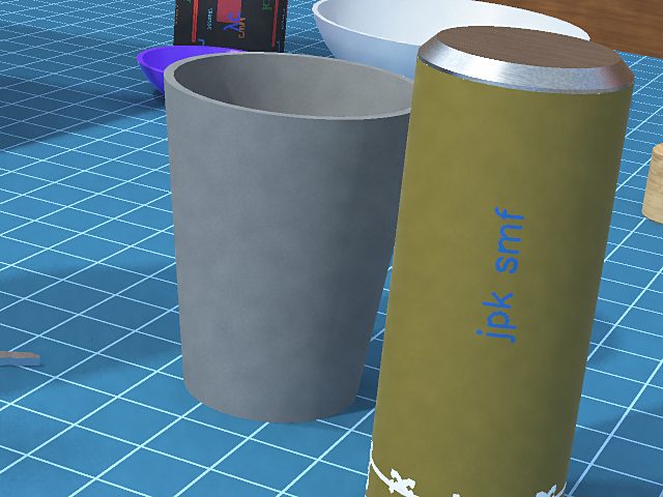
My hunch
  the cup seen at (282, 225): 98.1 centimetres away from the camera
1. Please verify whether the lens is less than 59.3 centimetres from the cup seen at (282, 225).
Yes
